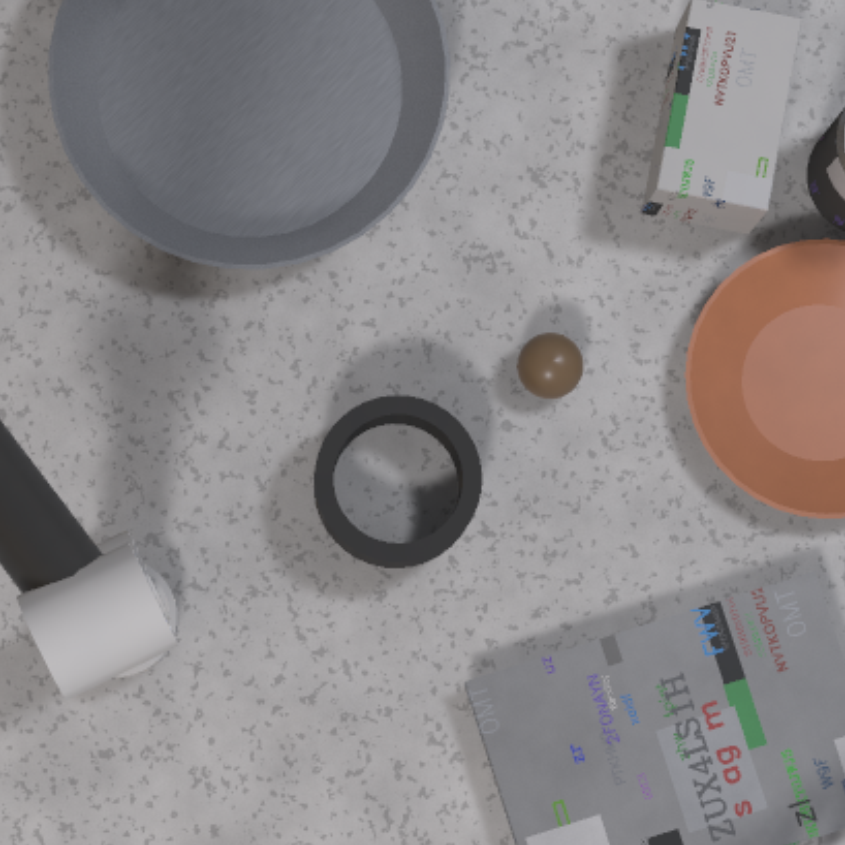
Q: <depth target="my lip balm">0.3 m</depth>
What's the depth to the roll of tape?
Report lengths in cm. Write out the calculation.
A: Real span ≈ 9.7 cm
Opposite edges: (315, 481), (480, 481)
Span in pixels = 480 - 315 = 165 px
Focal length ≈ 3070 px
Depth = focal length * real span / span in pixels = 3070 * 9.7 / 165 = 180.5 cm
